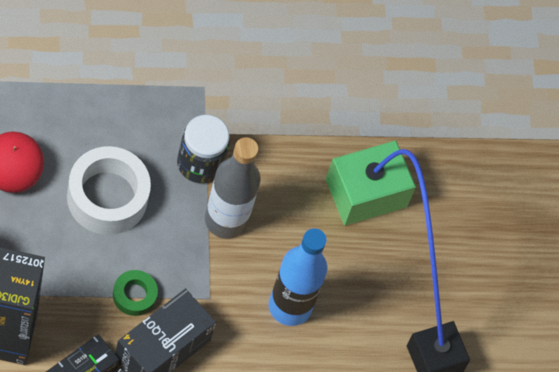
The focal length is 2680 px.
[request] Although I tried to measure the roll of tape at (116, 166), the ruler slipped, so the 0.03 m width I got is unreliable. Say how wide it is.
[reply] About 0.11 m.
